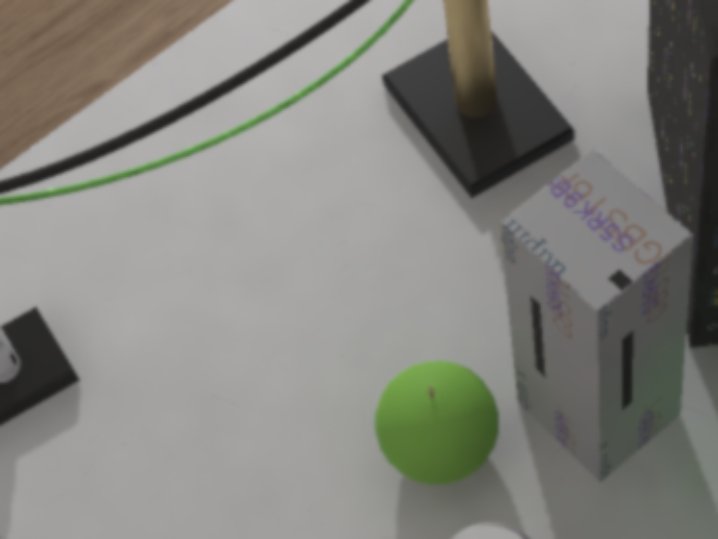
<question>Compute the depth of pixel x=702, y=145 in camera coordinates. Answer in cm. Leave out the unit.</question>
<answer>95</answer>
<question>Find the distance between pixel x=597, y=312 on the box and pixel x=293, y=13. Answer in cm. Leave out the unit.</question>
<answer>45.8</answer>
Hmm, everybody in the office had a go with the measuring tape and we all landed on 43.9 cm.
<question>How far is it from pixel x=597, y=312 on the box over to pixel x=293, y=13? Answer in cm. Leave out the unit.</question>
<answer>43.9</answer>
